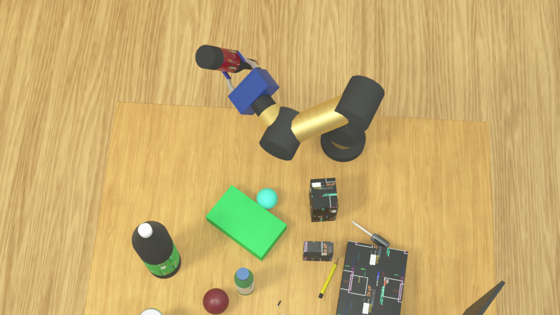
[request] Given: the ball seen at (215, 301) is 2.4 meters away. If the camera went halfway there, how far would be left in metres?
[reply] 1.2 meters
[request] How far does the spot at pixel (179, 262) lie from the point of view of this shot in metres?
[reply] 2.49 meters
